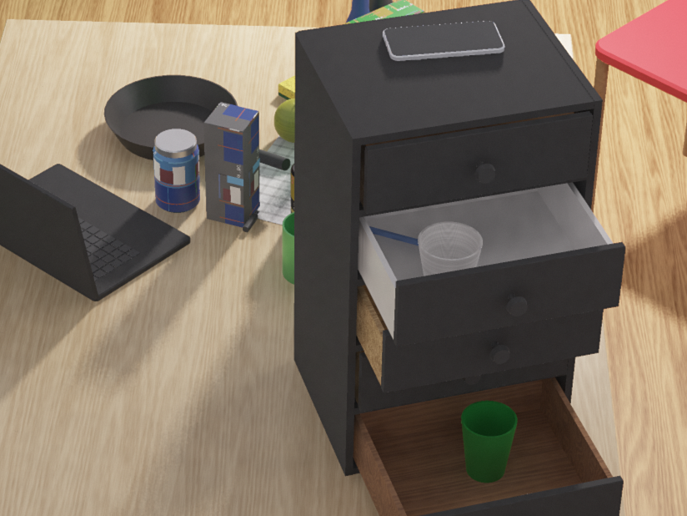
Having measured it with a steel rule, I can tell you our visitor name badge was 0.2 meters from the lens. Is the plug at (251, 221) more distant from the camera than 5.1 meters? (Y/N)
N
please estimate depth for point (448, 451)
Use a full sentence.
Relative to the camera, point (448, 451) sits at a depth of 3.2 meters.
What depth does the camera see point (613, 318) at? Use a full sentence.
The range from the camera to point (613, 318) is 4.6 meters.
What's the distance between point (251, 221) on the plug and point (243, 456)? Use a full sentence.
The direct distance between point (251, 221) on the plug and point (243, 456) works out to 0.6 meters.
